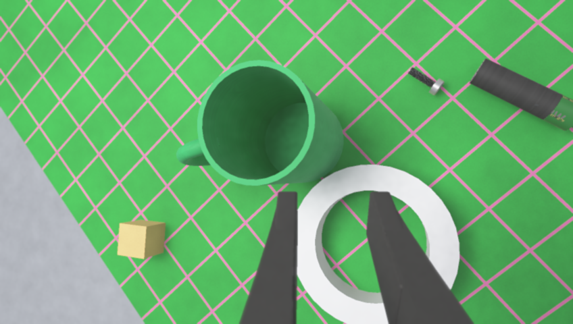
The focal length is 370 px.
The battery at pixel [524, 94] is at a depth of 0.23 metres.
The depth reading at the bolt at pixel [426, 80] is 0.257 metres.
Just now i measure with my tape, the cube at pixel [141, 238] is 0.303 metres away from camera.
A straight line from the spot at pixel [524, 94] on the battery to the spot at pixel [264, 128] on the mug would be 0.181 metres long.
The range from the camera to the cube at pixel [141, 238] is 0.303 metres.
